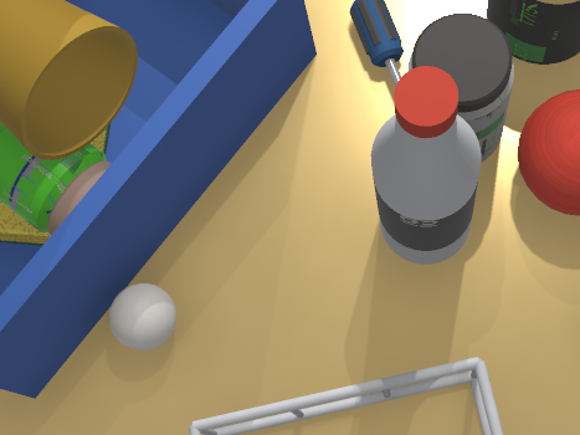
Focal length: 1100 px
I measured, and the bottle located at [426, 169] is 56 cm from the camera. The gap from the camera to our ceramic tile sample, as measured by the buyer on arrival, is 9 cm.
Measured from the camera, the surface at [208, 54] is 65 cm away.
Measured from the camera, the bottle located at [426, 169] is 56 cm away.
